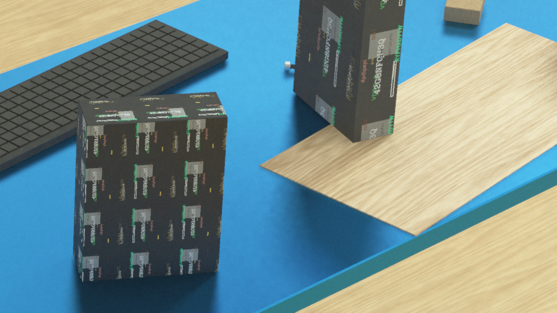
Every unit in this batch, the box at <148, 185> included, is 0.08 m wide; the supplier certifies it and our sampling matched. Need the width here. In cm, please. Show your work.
True size = 8.0 cm (given)
There's nothing to calculate: the width is 8.0 cm.
